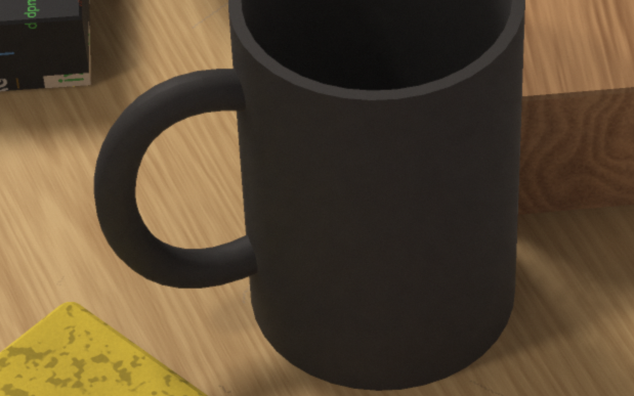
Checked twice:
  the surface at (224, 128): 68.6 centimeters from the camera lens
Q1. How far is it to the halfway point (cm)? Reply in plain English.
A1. That would be 34.3 centimeters.

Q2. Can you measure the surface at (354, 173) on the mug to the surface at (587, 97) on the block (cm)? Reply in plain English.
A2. Going straight from the surface at (354, 173) on the mug to the surface at (587, 97) on the block covers 8.7 centimeters.

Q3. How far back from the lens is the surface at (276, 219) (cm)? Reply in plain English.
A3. The camera is separated from the surface at (276, 219) by 59.5 centimeters.

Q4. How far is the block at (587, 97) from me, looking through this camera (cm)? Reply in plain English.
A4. Measured from the camera, the block at (587, 97) is 63.2 centimeters away.

